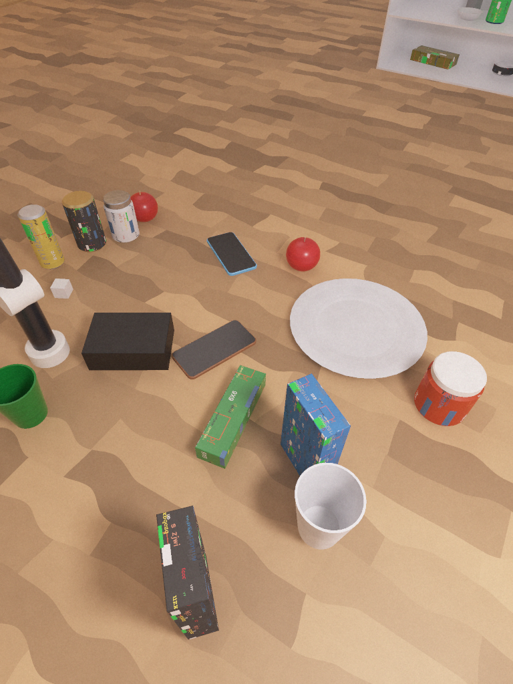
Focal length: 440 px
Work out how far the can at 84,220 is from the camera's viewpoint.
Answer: About 95.1 cm.
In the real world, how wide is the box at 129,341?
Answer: About 10.8 cm.
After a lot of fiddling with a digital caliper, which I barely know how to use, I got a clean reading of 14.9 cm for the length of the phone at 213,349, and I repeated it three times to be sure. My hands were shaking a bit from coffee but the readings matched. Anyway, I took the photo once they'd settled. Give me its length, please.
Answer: 14.9 cm.
